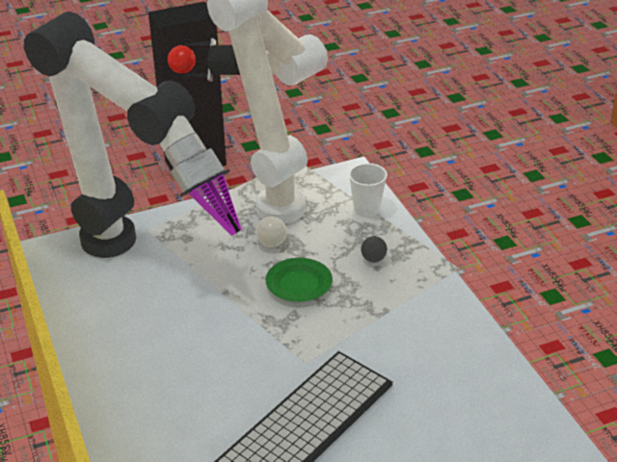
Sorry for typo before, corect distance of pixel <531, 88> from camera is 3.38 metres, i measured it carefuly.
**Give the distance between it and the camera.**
3.38 metres

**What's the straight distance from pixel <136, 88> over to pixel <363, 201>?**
0.46 metres

